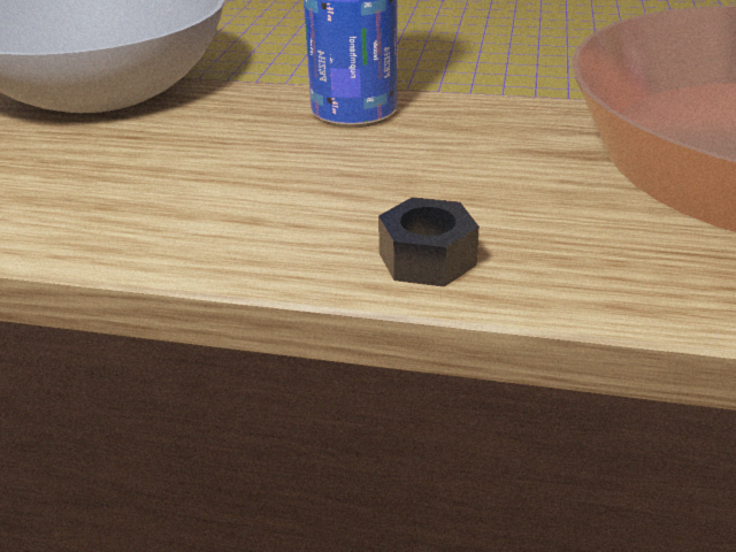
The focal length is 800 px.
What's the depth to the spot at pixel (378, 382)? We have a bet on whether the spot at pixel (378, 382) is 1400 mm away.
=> ~1266 mm.
